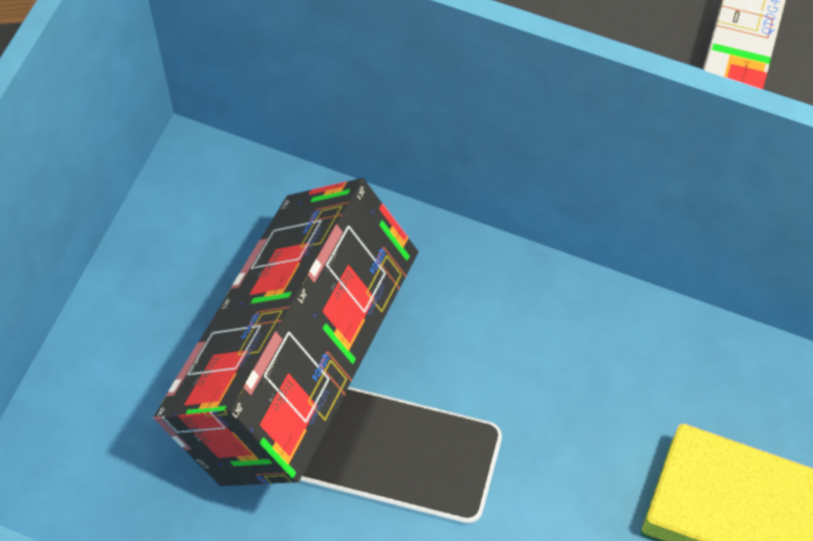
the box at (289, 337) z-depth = 875 millimeters
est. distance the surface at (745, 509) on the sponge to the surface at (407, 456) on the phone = 215 millimeters
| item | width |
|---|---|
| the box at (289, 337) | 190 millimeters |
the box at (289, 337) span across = 190 millimeters
